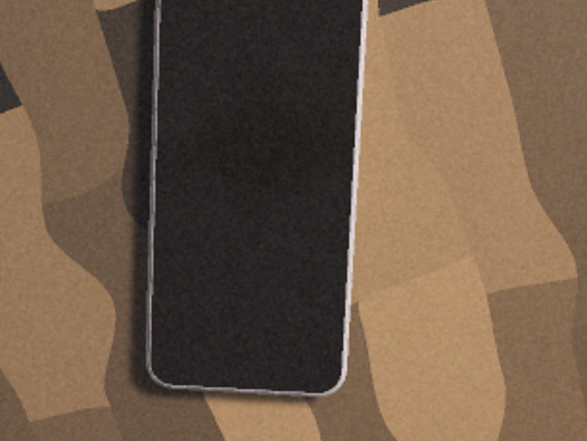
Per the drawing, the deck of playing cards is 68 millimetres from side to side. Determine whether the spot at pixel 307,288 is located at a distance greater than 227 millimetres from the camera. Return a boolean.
true
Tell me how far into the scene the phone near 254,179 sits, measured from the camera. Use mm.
It's roughly 338 millimetres from the lens.
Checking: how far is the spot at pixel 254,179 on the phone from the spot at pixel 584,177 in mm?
The distance is about 117 millimetres.
